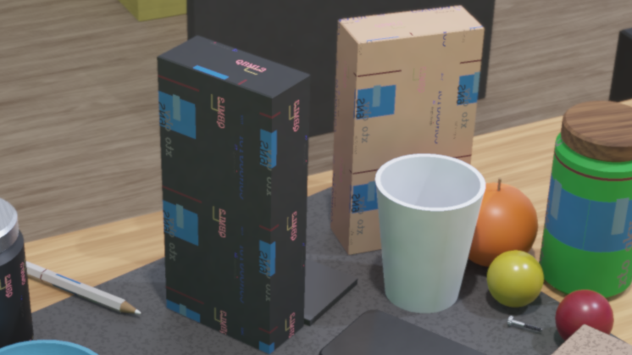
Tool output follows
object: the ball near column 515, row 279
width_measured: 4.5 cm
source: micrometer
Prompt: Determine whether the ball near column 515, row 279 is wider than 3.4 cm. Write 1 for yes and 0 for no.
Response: 1

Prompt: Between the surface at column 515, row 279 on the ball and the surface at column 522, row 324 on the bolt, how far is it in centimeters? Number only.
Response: 3.7

